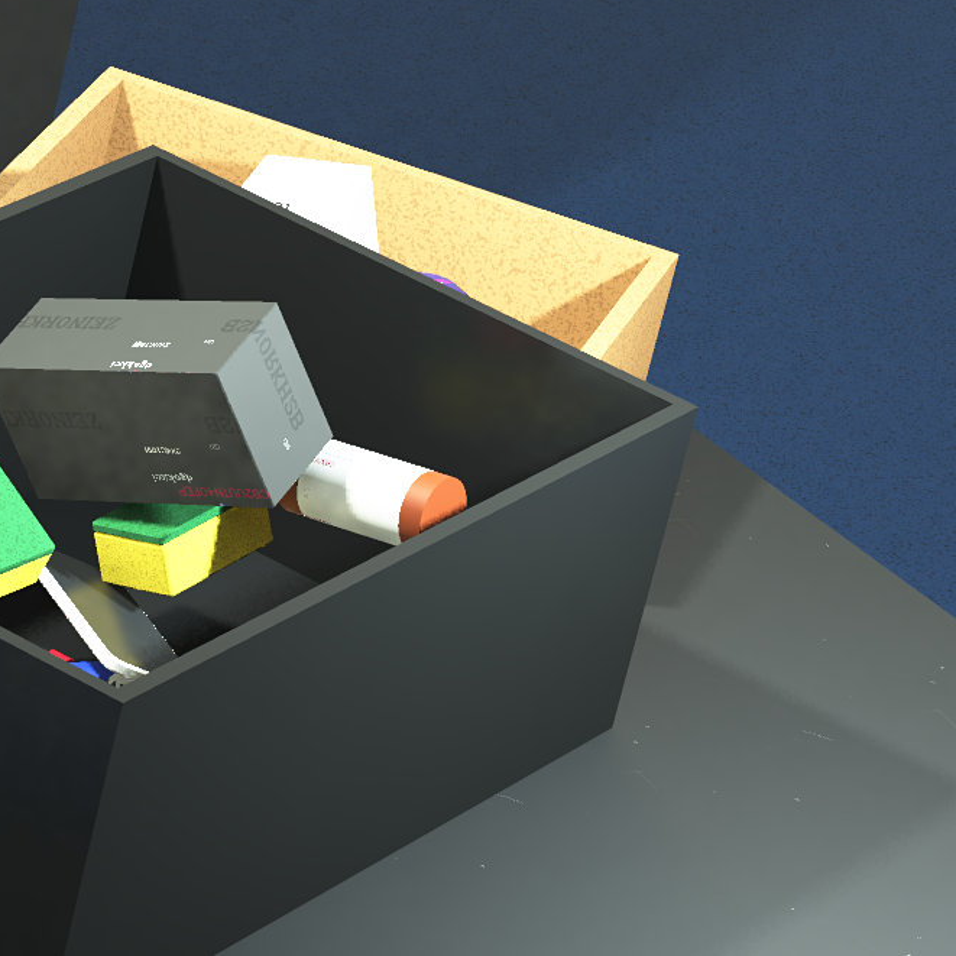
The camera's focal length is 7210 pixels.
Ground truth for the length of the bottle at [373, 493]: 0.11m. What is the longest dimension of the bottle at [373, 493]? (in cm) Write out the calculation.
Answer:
Real size = 11.0 cm, as given
So the length is 11.0 cm.
